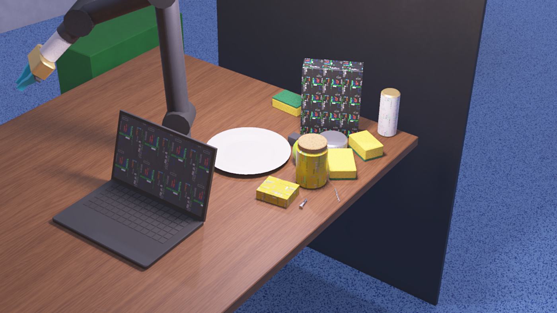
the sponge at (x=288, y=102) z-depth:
2.39 metres
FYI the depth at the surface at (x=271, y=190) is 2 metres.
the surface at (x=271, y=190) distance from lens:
2 metres
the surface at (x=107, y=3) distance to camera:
1.96 metres
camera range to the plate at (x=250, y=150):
2.19 metres
